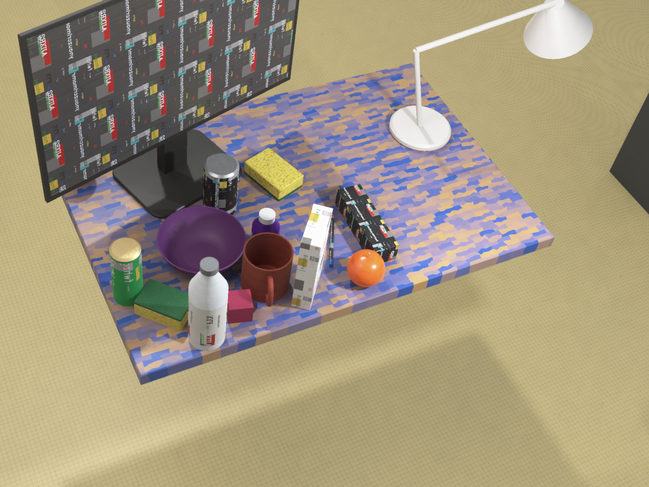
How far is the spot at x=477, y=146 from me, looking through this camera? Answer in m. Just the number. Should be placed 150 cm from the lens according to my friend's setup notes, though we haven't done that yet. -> 2
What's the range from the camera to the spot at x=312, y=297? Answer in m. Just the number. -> 1.64
